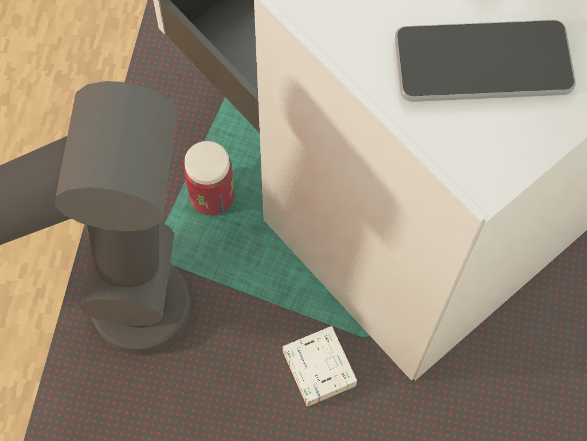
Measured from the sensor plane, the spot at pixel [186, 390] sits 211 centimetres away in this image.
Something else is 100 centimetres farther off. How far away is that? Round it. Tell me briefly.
That comes to 311 centimetres.
